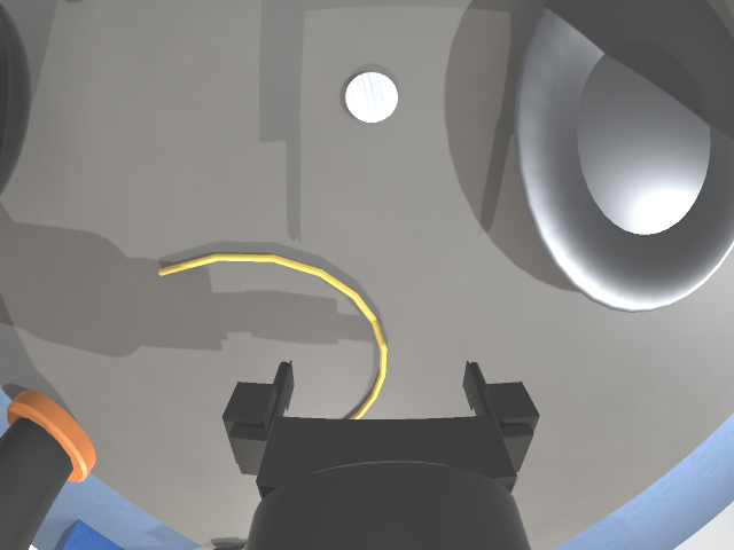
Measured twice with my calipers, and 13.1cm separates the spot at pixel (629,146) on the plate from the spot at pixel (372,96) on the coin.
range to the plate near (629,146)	15.1cm.
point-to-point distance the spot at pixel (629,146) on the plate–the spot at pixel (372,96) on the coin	13.1cm.
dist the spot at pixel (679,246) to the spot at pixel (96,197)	32.3cm.
